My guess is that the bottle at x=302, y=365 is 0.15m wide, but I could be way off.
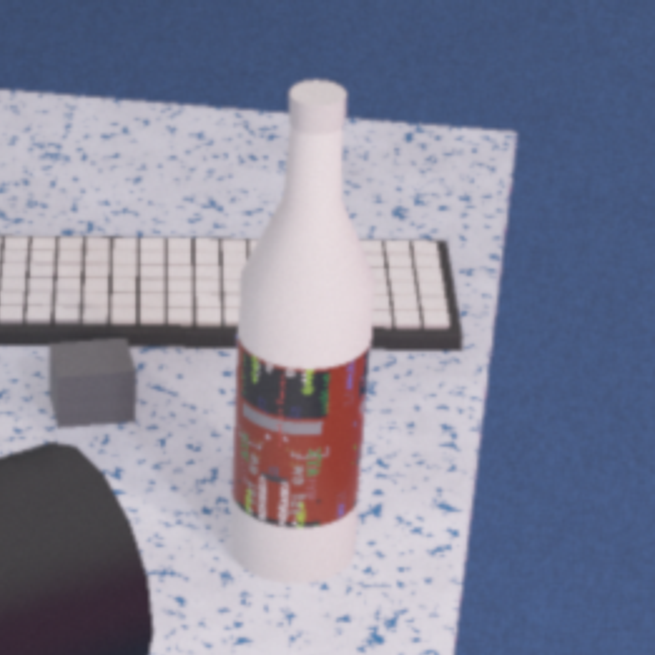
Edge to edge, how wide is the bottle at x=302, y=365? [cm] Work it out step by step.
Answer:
Distance ~ 158.3 cm
Opposite edges: (240, 329), (370, 335)
Span in the image = sqrt((370 - 240)**2 + (335 - 329)**2) = 130 px
Focal length ~ 2800 px
Actual span = distance * span in the image / focal length = 158.3 * 130 / 2800 = 7.3 cm
